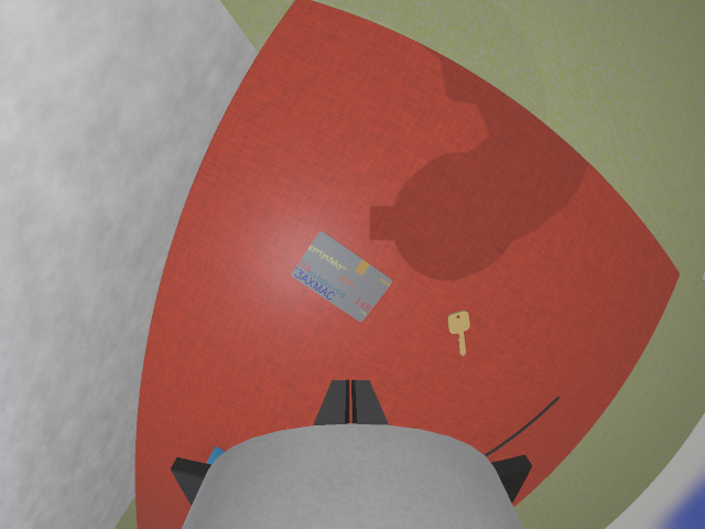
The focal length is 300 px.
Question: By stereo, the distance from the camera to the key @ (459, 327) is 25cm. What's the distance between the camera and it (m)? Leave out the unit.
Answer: 0.25

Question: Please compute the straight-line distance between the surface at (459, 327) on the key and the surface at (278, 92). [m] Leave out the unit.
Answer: 0.25

